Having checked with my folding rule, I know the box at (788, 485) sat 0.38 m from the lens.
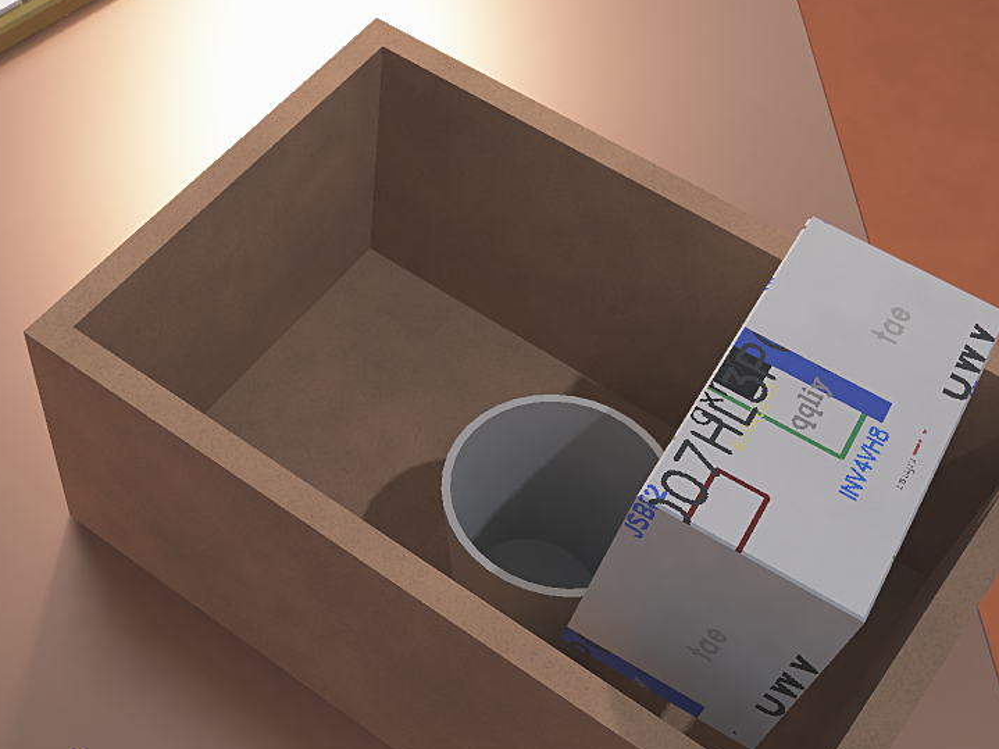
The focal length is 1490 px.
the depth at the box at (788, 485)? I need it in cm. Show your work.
Distance = 38.0 cm (given)
No estimate is needed, so the answer is 38.0 cm.
